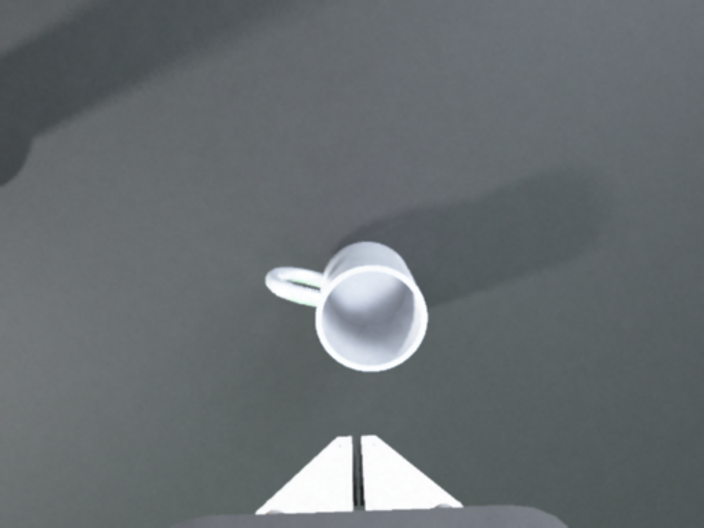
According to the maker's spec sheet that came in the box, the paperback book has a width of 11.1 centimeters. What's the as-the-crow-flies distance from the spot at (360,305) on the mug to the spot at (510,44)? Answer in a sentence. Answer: The distance is about 20.9 centimeters.
